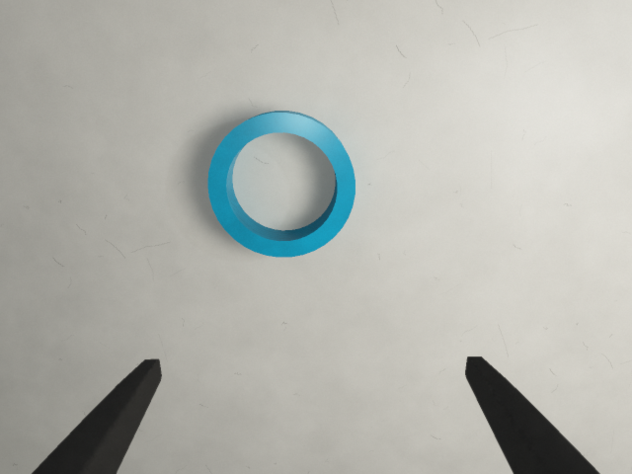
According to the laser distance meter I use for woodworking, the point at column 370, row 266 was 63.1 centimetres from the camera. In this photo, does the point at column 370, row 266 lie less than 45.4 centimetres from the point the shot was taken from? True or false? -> false
